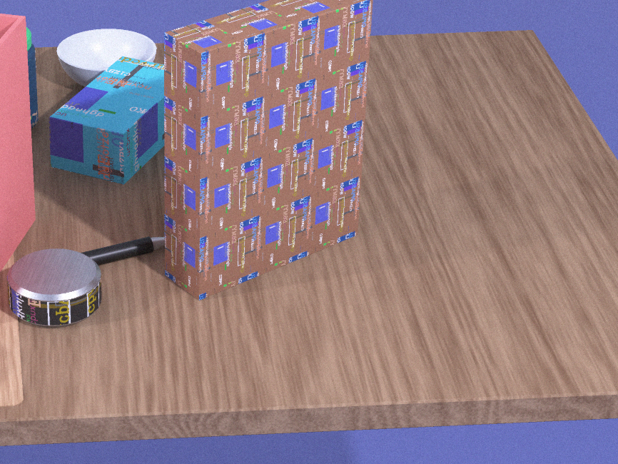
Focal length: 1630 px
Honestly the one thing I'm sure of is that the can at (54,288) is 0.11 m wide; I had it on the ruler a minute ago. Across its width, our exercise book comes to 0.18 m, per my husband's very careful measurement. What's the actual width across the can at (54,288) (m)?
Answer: 0.11 m
